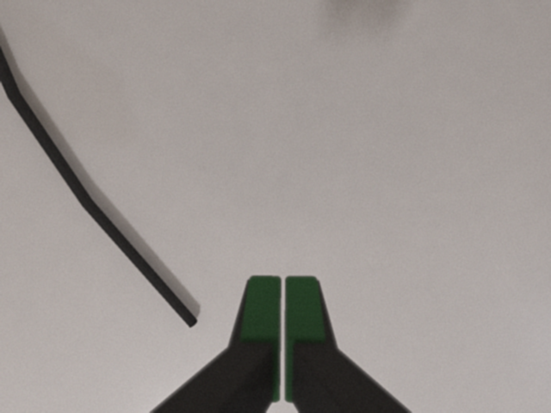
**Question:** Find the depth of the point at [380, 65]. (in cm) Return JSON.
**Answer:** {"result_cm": 13.9}

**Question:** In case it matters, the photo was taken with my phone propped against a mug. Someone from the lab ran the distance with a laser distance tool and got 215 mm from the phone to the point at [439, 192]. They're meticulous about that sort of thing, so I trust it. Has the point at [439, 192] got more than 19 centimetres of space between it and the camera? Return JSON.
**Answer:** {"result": true}

